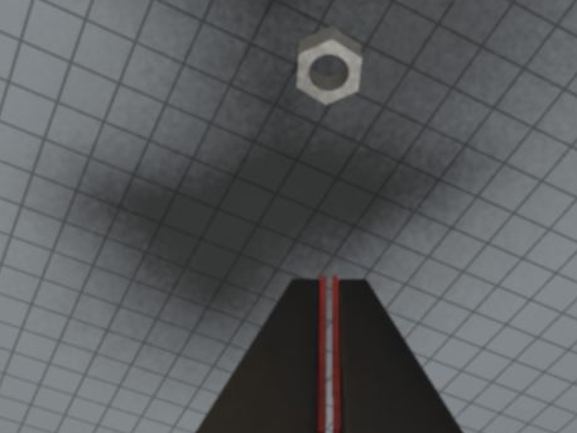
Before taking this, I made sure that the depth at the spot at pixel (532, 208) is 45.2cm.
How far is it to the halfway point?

22.6cm.

